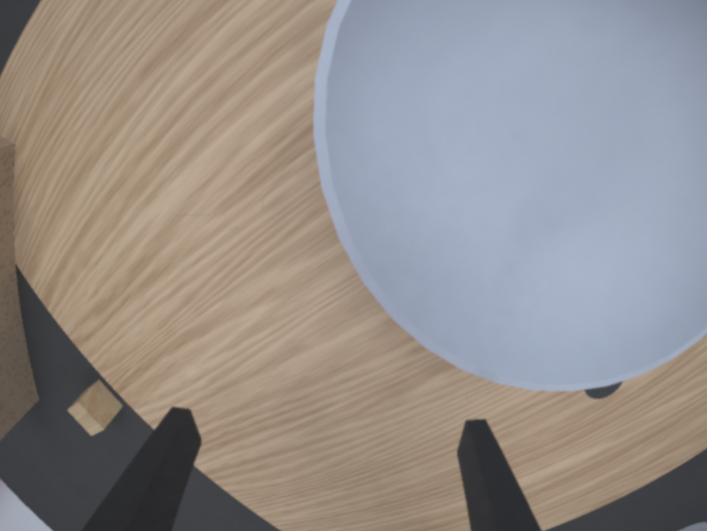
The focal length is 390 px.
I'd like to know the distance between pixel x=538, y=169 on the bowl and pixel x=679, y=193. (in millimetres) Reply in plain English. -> Straight-line distance, pixel x=538, y=169 on the bowl to pixel x=679, y=193: 60 millimetres.
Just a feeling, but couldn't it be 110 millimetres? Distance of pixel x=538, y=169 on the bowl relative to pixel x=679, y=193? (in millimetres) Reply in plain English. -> Measured in 3D, the distance from pixel x=538, y=169 on the bowl to pixel x=679, y=193 is 60 millimetres.
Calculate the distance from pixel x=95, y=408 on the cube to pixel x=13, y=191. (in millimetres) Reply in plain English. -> Between pixel x=95, y=408 on the cube and pixel x=13, y=191, the distance is 138 millimetres.
